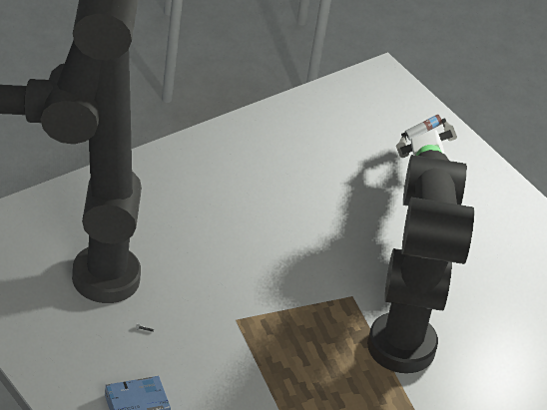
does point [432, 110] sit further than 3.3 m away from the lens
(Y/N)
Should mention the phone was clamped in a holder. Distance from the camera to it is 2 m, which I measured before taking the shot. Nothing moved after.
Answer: N
